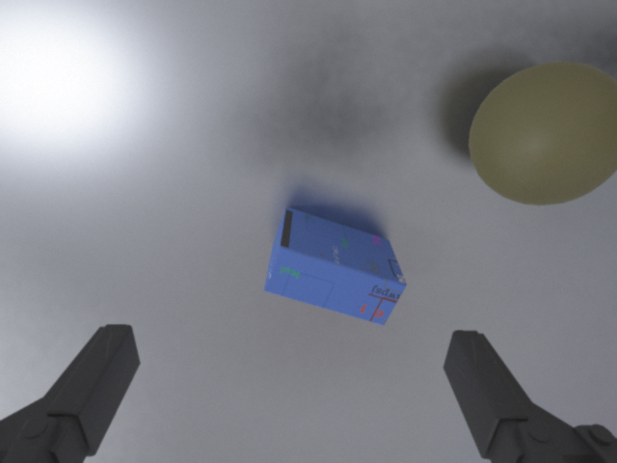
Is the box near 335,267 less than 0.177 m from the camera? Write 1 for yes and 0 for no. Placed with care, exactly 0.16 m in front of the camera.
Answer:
1
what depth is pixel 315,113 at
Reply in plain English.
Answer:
The depth is 0.174 m.
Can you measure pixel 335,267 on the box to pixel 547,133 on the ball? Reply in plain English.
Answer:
I get 0.091 m.
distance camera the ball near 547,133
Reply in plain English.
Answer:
Depth: 0.127 m.
